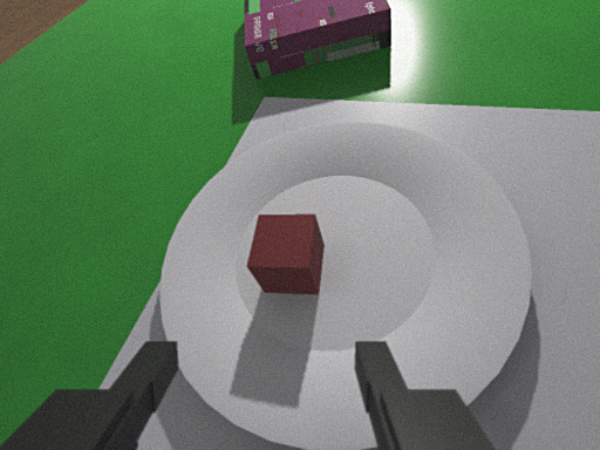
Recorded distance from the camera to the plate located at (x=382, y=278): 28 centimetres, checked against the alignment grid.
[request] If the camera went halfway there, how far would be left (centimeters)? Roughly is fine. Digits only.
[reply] 14
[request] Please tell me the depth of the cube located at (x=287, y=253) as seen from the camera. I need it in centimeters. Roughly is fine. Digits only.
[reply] 26
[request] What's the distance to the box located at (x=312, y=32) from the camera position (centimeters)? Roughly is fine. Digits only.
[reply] 43
